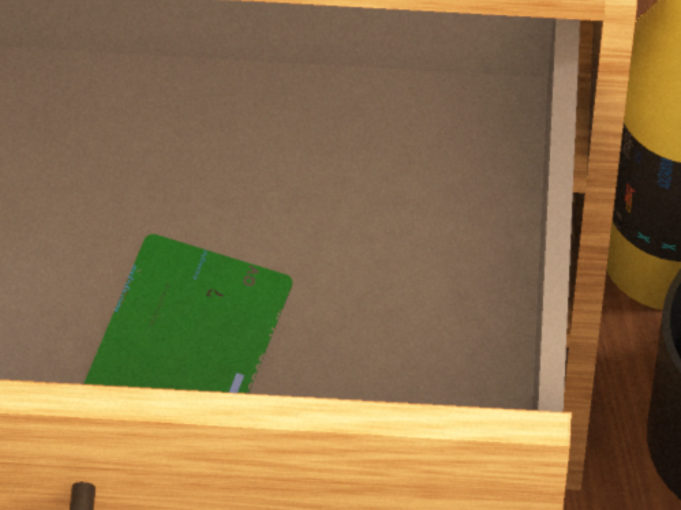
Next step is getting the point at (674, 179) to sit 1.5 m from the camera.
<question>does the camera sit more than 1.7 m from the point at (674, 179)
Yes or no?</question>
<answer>yes</answer>
